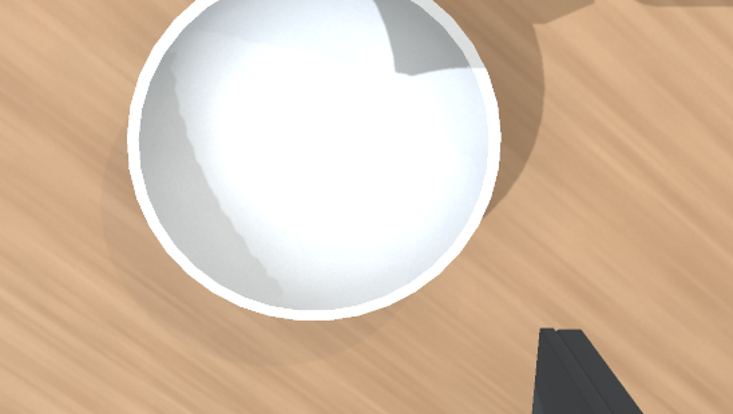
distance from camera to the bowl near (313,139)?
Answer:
About 238 mm.
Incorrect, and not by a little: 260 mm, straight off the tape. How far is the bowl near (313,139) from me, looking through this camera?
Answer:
260 mm.
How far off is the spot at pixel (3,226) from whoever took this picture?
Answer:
About 267 mm.
